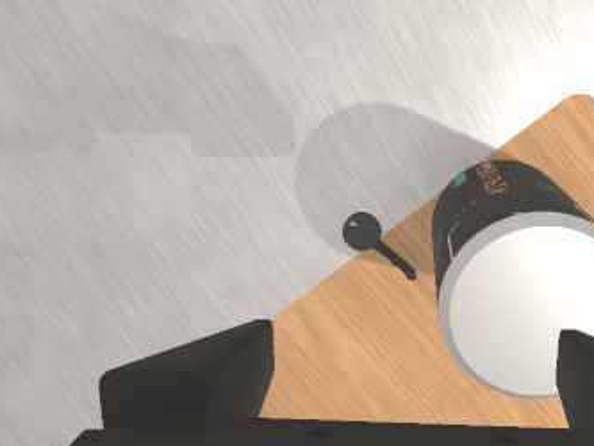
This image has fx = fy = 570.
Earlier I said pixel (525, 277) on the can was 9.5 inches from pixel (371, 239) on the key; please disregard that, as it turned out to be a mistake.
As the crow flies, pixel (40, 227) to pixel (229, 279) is 4.3 inches.
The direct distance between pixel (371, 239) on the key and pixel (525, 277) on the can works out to 4.9 inches.
